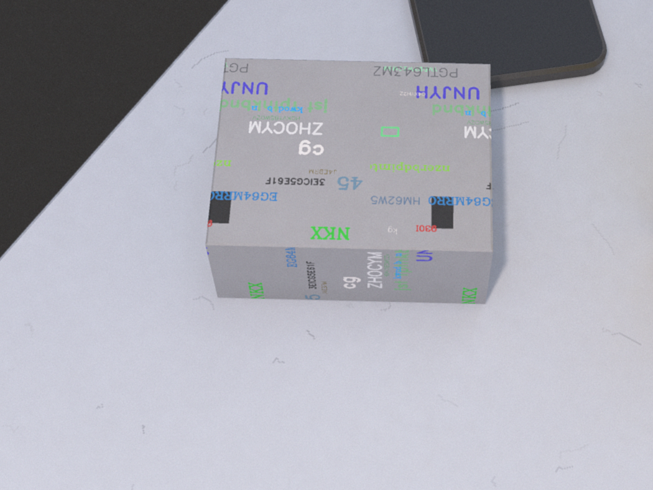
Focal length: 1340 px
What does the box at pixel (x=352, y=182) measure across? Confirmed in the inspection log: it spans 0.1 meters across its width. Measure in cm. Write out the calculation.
Real span ≈ 10.0 cm (given)
No estimate is needed, so the answer is 10.0 cm.
